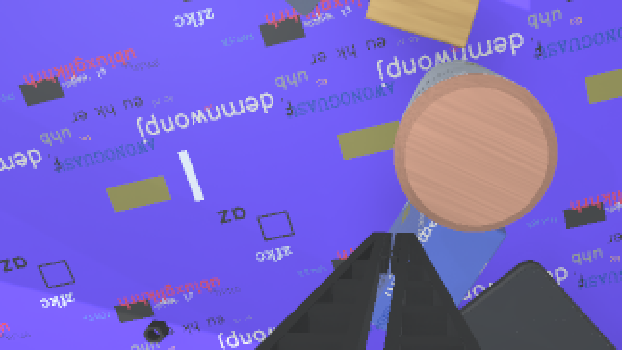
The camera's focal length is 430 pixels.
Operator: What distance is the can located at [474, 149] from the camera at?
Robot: 12.6 cm from the camera.
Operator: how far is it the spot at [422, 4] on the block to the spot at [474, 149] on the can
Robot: I'd say 10.5 cm.
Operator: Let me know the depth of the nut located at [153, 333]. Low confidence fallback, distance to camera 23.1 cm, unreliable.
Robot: Roughly 35.5 cm from the viewpoint.
